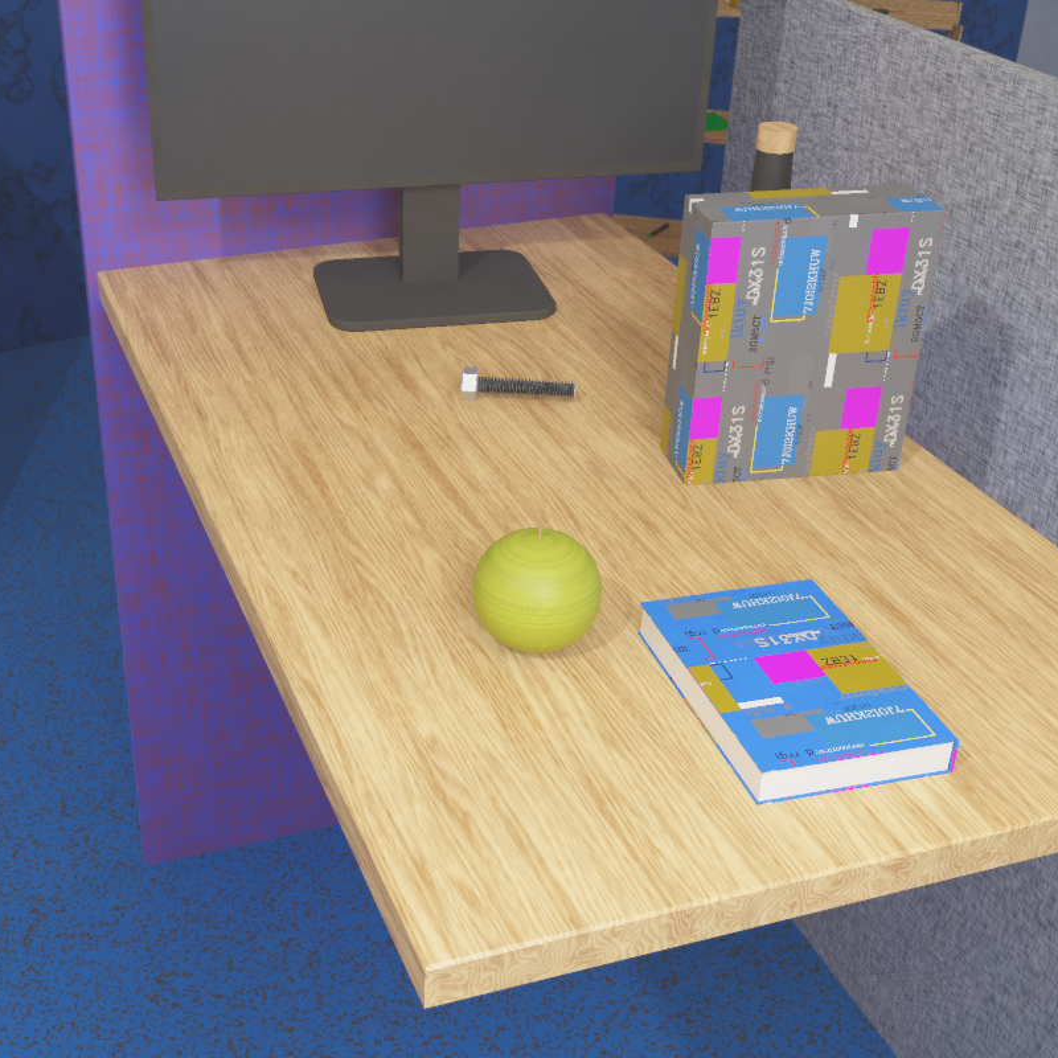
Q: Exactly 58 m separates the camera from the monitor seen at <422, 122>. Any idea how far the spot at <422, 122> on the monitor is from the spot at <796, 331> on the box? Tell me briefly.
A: Just about 18.3in.
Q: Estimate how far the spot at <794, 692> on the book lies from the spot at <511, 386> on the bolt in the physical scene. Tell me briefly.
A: Looks like 18.4in.
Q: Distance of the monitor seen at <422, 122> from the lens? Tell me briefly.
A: That 58 m doesn't fit this picture. I'd estimate 58in.
